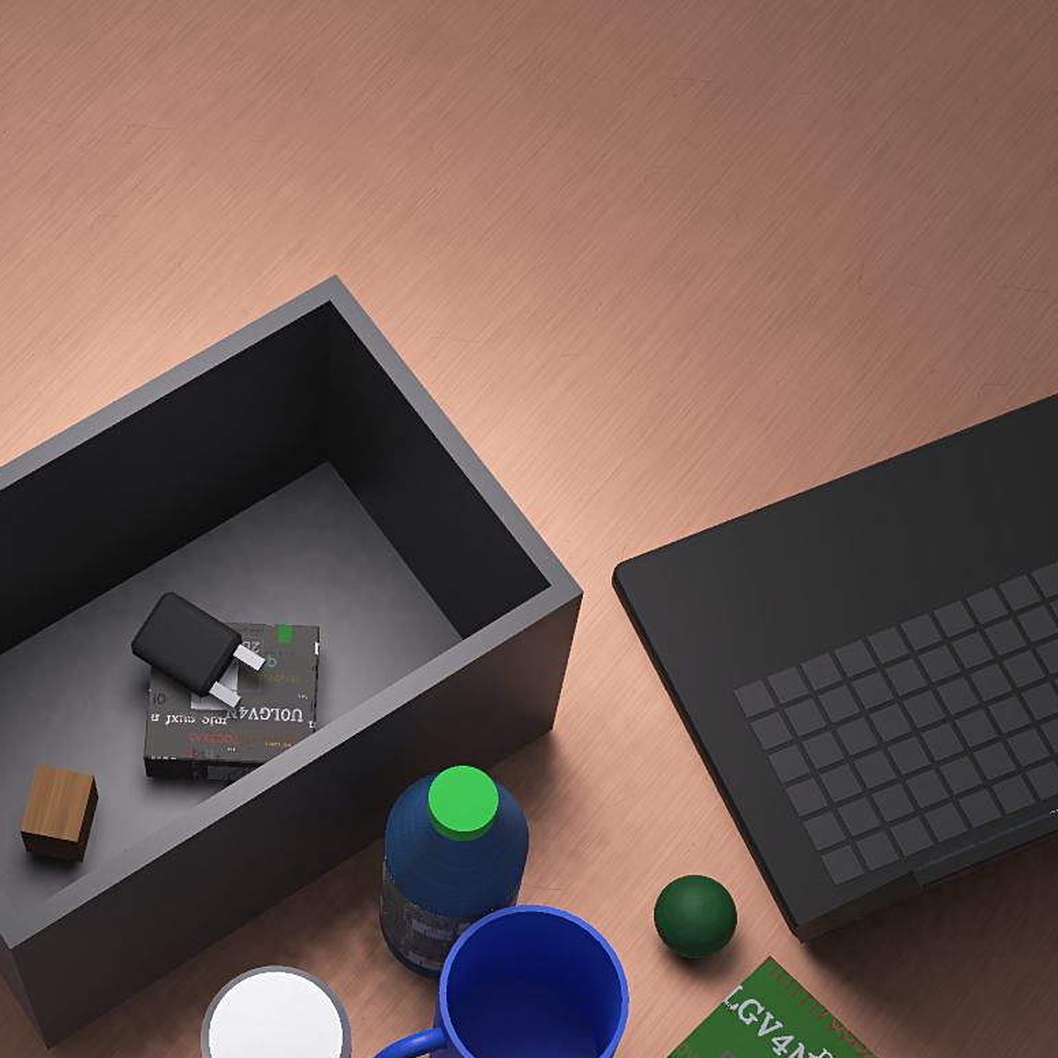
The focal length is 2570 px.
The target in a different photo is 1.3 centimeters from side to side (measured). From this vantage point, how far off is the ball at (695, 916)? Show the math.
Physical size ≈ 3.9 cm
Edges: (654, 916), (736, 916)
Size in the image = 736 − 654 = 82 px
Distance from the camera = focal length × physical size ÷ size in the image = 2570 × 3.9 ÷ 82 = 122.2 cm
